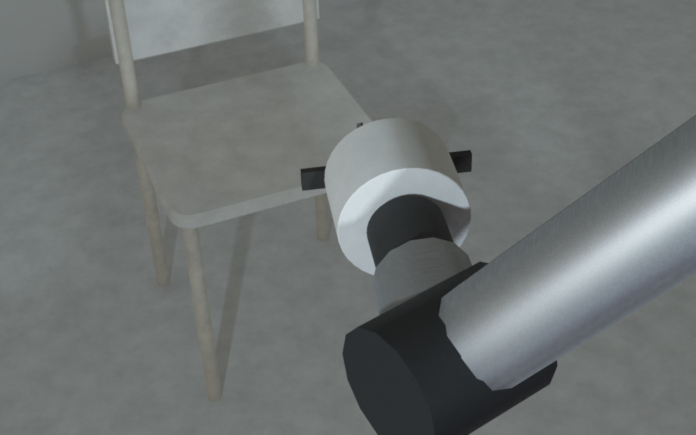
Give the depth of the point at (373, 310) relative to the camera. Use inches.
99.5 in
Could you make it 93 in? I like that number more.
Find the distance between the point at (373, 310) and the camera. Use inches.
99.5 in
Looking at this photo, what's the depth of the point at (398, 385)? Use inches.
23.7 in
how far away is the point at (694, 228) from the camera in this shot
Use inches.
20.4 in
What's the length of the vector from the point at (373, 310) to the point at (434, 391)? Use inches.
76.5 in
